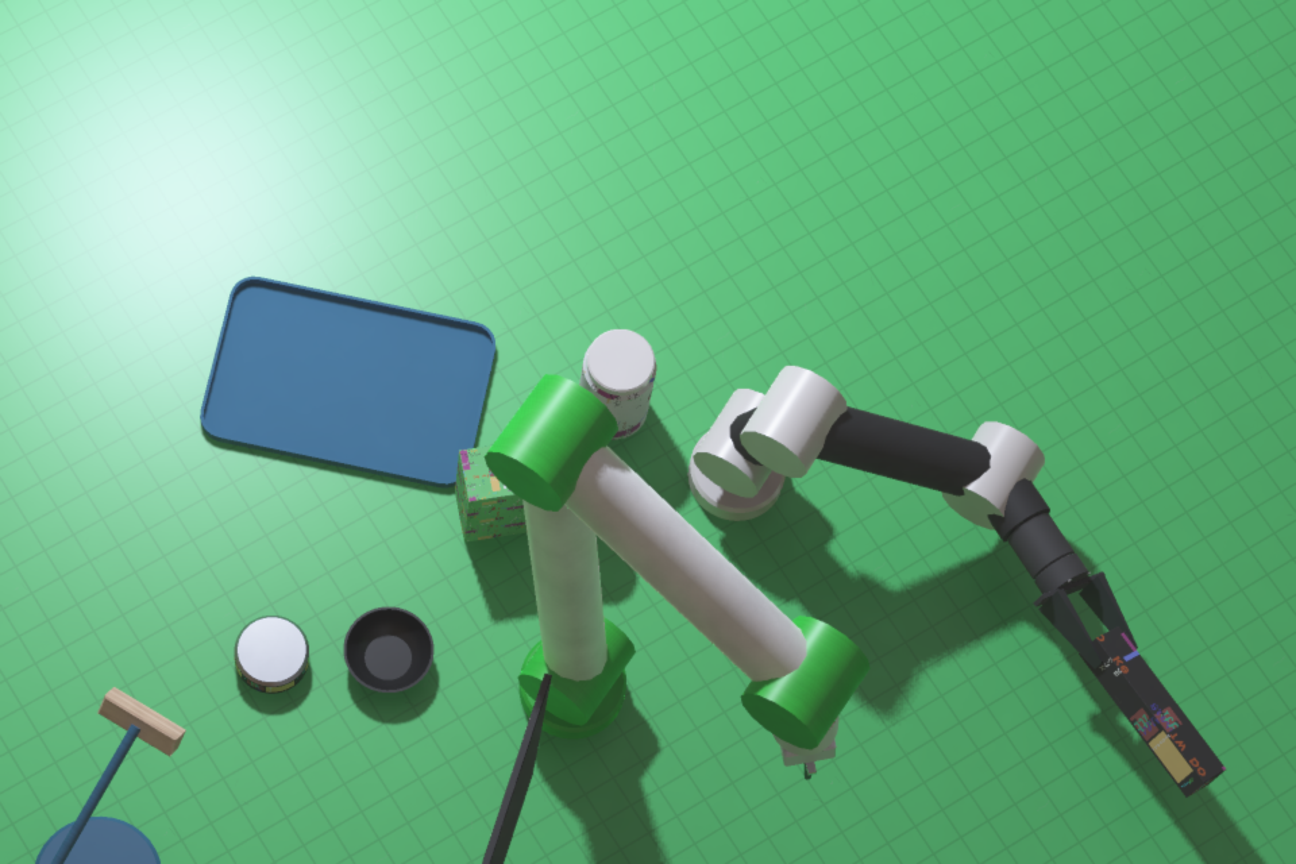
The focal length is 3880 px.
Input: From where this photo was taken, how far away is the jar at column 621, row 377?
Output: Somewhere near 443 cm.
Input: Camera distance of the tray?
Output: That's 456 cm.
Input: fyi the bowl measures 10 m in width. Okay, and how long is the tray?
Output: I'd put the tray at 32 cm.
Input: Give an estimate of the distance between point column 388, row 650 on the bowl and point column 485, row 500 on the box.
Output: approx 22 cm
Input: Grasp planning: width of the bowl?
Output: It looks closer to 10 cm, so I'd double-check that 10 m.
